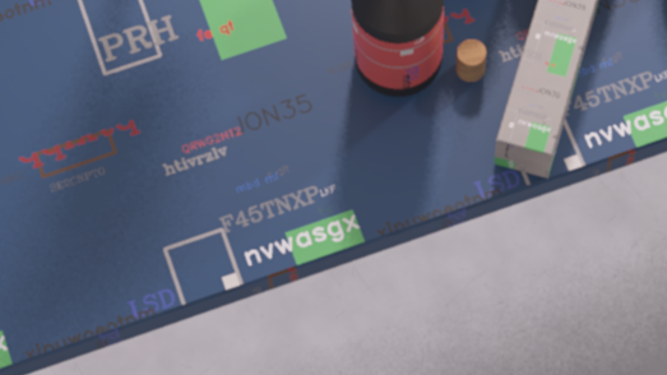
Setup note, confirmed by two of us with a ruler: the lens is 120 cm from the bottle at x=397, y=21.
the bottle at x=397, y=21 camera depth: 120 cm
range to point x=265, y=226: 126 cm
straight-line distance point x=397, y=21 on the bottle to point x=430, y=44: 4 cm
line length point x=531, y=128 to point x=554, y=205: 86 cm
